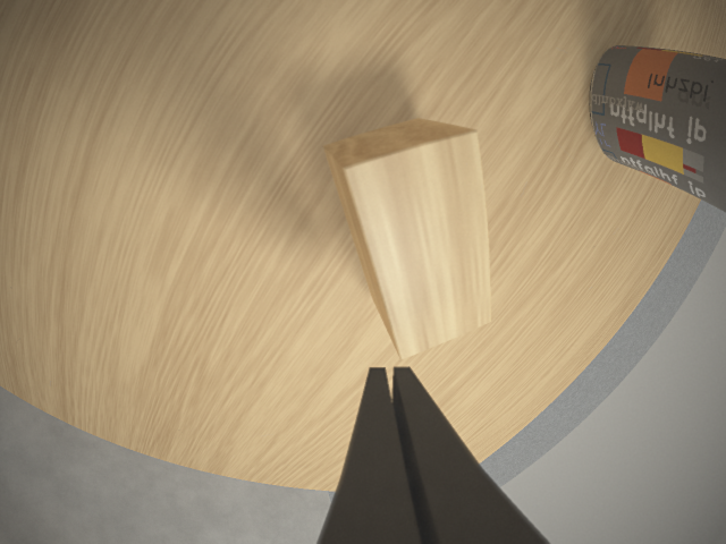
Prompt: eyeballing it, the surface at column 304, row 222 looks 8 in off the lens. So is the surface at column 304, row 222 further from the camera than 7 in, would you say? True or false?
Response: false

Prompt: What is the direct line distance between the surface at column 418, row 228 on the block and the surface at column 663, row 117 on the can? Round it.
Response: My estimate is 5 in.

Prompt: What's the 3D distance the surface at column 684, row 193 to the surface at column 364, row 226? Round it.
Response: I'd say 13 in.

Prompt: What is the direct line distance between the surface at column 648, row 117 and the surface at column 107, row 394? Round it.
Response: Roughly 13 in.

